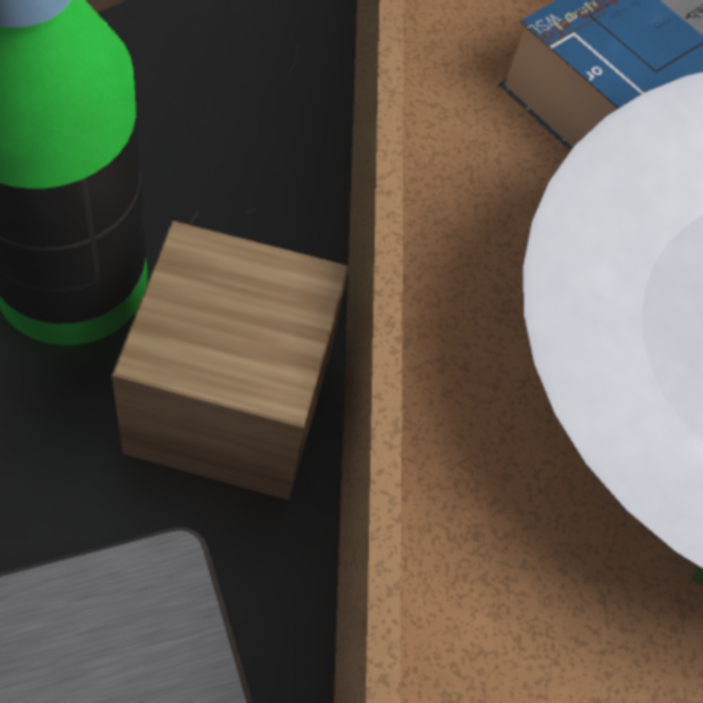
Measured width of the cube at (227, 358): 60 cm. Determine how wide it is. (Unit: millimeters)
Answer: About 60 mm, going by the photo. Is 60 cm a typo?
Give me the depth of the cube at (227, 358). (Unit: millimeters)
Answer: 331 mm
